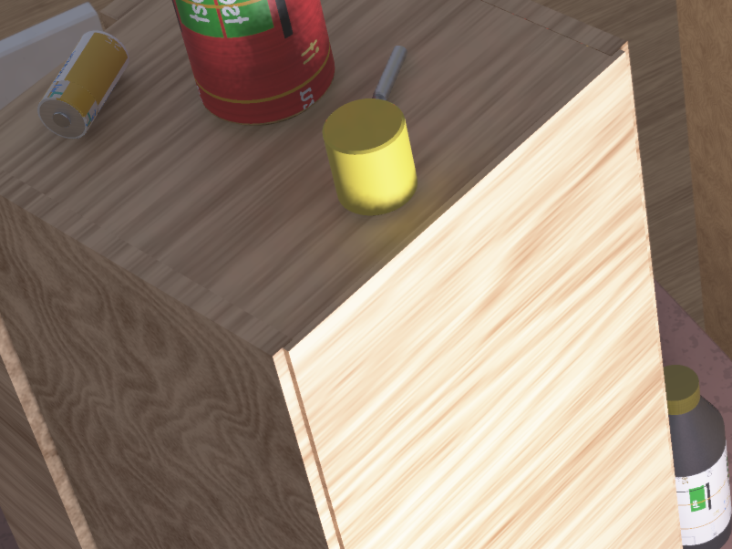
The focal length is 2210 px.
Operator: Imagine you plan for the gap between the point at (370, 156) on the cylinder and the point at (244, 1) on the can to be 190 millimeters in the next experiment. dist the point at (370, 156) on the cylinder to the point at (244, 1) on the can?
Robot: 93 millimeters
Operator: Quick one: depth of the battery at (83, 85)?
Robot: 1041 millimeters
